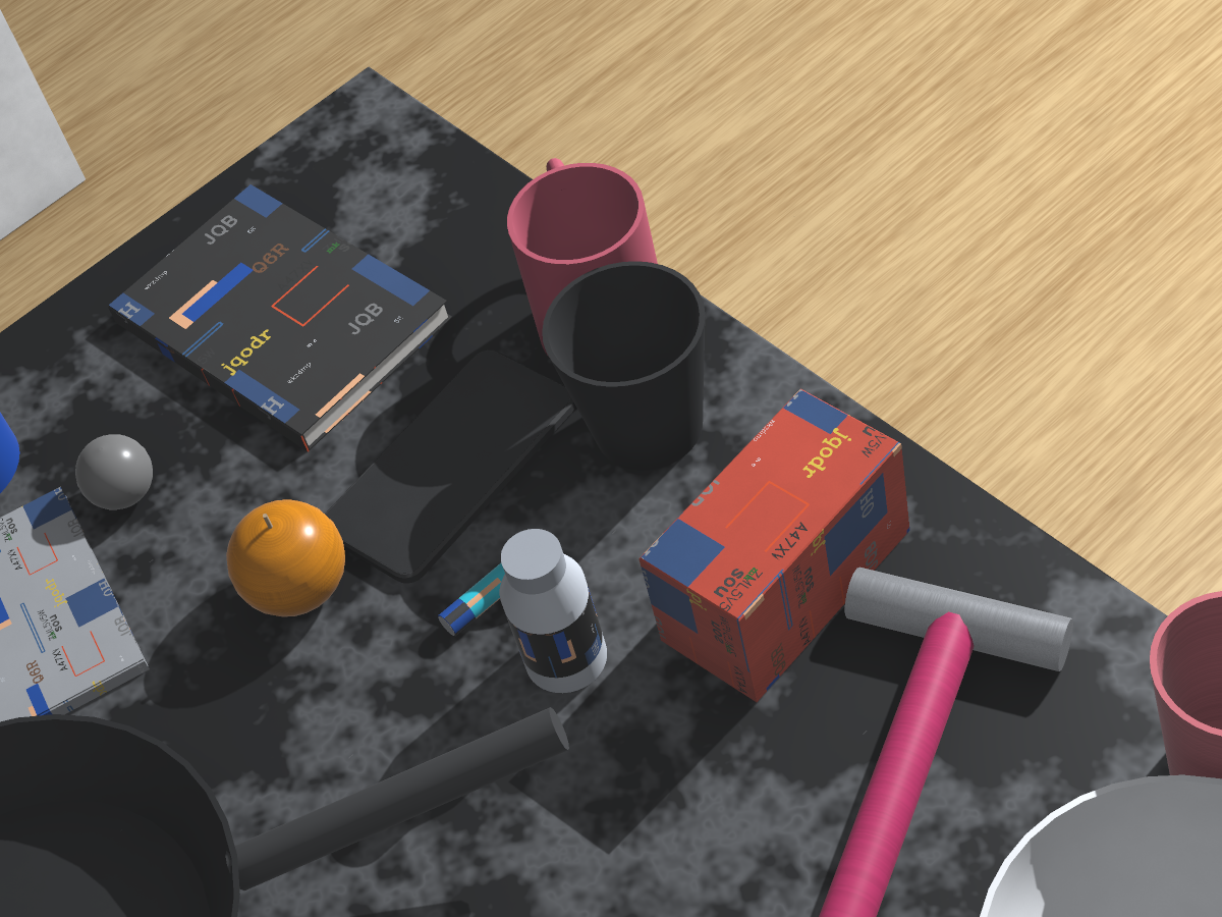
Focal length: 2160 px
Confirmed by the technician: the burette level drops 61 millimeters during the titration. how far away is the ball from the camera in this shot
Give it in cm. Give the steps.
Actual span: about 4.2 cm
Opposite edges: (75, 471), (152, 471)
Span in the image = 152 - 75 = 77 px
Distance = focal length * actual span / span in the image = 2160 * 4.2 / 77 = 117.8 cm
